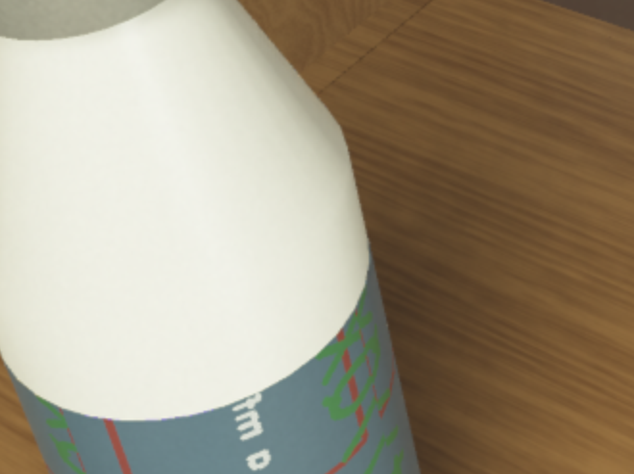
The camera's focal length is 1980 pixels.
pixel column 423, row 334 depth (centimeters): 37.5
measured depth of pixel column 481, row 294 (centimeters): 38
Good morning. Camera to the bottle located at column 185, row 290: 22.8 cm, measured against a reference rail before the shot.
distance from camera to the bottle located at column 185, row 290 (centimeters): 22.8
